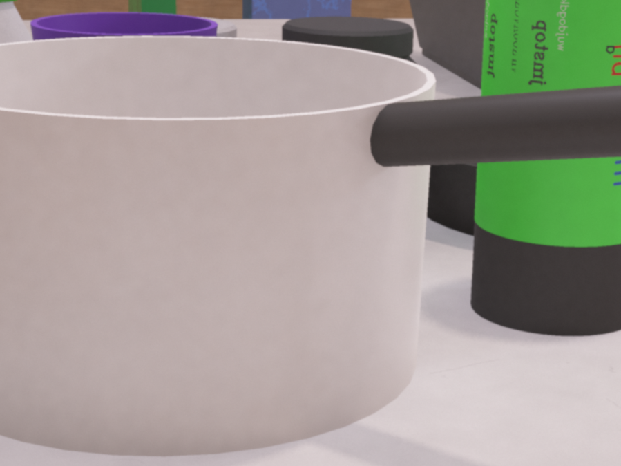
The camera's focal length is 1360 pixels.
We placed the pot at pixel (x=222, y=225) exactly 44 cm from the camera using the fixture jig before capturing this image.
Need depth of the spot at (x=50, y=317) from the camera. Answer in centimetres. Approximately 45.2 centimetres
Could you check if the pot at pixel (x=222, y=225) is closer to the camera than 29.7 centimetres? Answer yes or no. No
